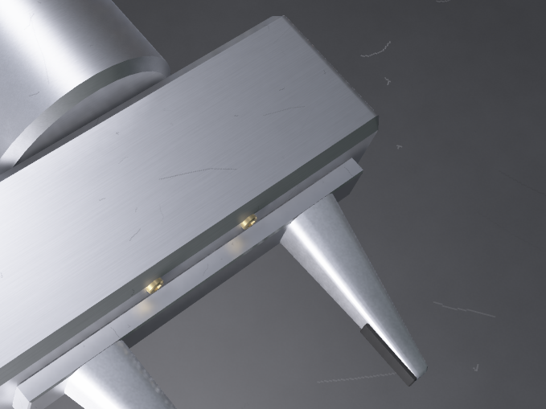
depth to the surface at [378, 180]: 65.1 cm
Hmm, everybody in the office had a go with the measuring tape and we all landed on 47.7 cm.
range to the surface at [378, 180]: 47.7 cm
